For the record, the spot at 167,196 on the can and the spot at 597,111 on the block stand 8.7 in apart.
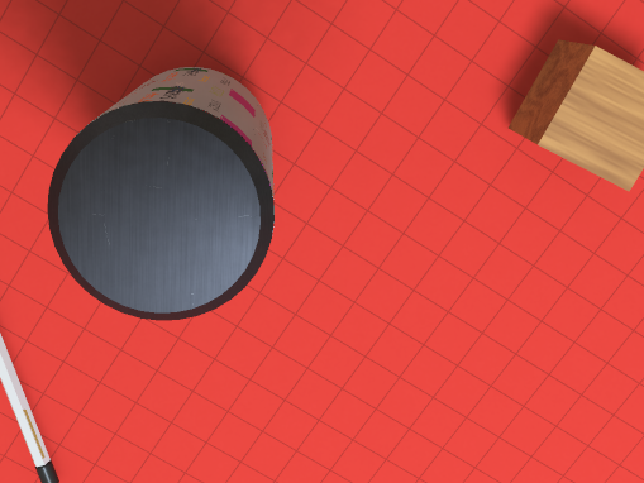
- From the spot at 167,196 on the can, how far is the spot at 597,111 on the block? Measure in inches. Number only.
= 8.7
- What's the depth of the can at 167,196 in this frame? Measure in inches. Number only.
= 12
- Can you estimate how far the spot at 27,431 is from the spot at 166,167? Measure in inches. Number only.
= 10.2
